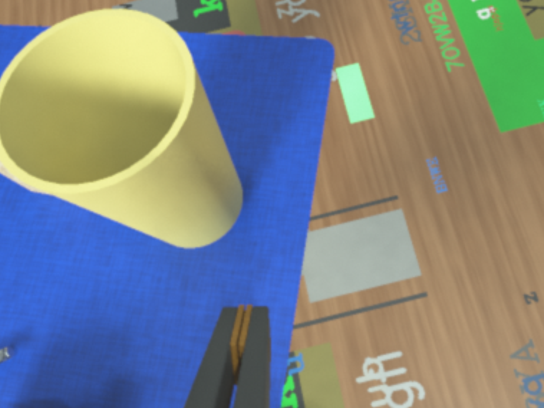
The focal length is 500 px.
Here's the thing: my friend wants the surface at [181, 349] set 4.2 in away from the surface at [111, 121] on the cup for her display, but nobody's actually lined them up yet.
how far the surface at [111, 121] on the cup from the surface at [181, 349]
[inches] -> 4.4 in.
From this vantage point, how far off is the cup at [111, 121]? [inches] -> 9.4 in.
